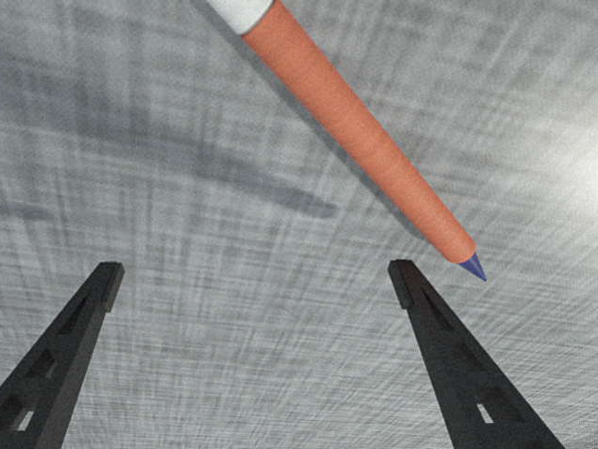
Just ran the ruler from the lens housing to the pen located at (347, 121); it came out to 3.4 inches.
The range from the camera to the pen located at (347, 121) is 3.4 inches.
